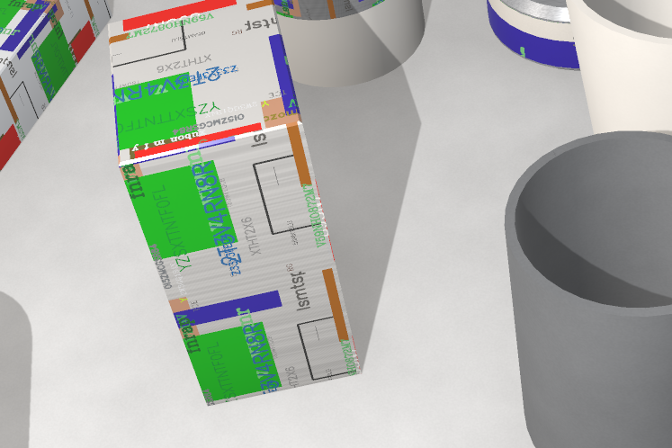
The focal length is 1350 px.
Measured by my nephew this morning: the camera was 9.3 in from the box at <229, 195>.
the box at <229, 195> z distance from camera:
9.3 in.
